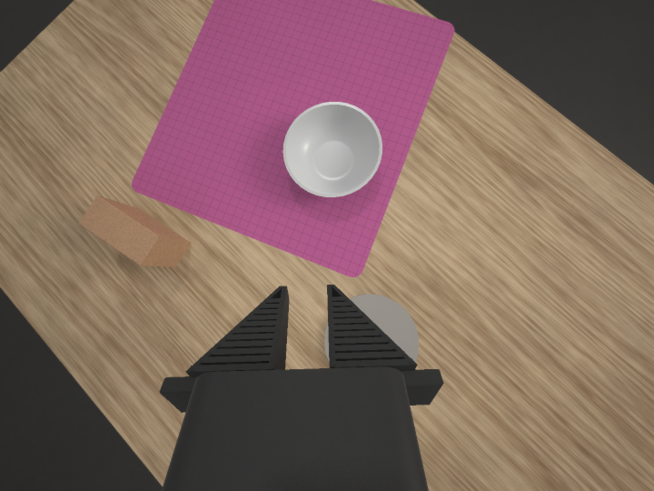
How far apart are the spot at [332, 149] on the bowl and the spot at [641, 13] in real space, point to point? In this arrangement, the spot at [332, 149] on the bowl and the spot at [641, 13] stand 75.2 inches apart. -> 75.2 inches
